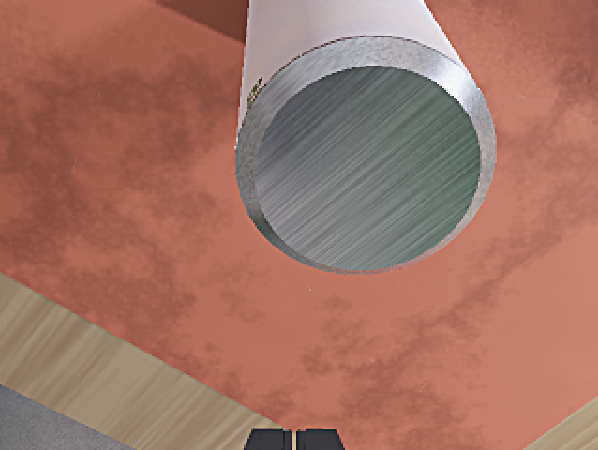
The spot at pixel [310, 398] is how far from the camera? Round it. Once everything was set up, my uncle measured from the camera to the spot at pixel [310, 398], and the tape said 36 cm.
36 cm
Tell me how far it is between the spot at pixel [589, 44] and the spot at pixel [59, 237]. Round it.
22 cm
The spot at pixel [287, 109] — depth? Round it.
14 cm
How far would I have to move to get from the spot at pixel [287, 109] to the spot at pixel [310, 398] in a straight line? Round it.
24 cm
